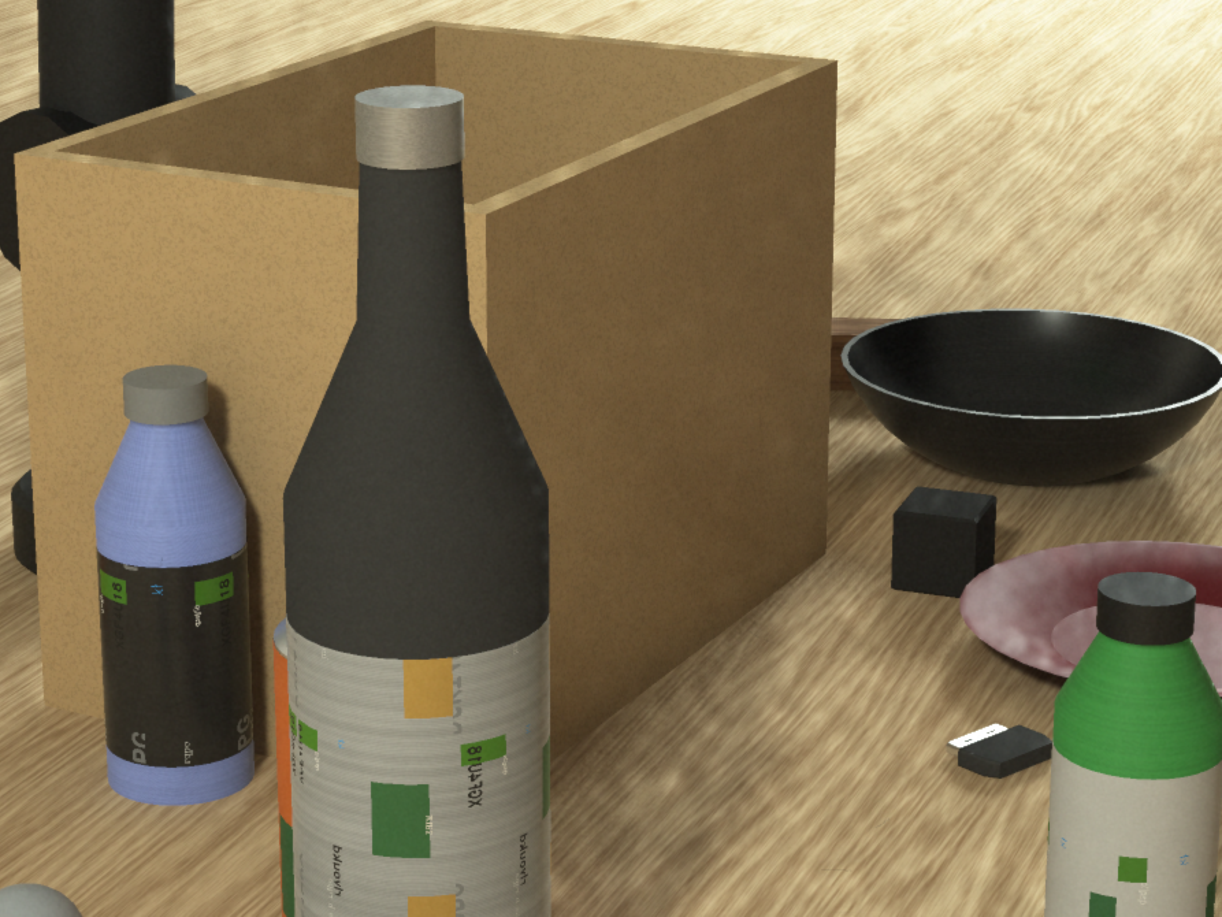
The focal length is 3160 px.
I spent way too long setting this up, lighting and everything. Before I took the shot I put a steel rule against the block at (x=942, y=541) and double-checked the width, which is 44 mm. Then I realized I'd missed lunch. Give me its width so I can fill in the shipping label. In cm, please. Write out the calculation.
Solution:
True span ≈ 4.4 cm (as stated)
No estimate is needed, so the answer is 4.4 cm.
